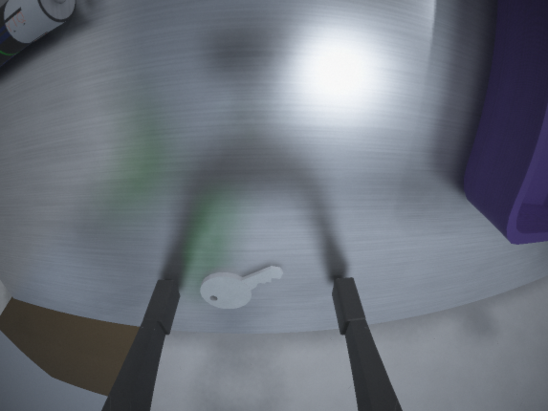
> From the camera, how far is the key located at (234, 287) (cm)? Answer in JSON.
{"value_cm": 11.7}
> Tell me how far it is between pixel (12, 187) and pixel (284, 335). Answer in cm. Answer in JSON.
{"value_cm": 45.5}
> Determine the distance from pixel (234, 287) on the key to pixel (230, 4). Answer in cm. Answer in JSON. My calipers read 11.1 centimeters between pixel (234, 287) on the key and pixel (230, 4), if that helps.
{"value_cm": 11.1}
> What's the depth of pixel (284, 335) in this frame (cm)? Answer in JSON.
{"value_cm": 42.6}
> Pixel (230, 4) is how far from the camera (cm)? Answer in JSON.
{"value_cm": 6}
